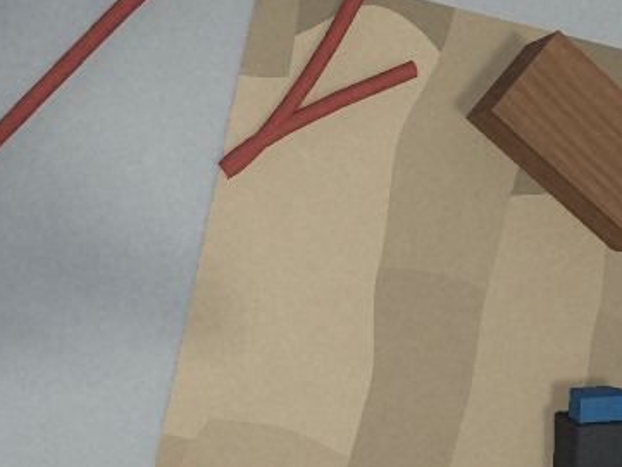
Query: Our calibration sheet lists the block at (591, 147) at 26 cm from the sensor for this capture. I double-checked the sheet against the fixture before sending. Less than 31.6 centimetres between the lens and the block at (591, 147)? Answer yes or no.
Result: Yes.
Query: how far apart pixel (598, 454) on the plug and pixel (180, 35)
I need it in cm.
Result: Approx. 22.7 centimetres.
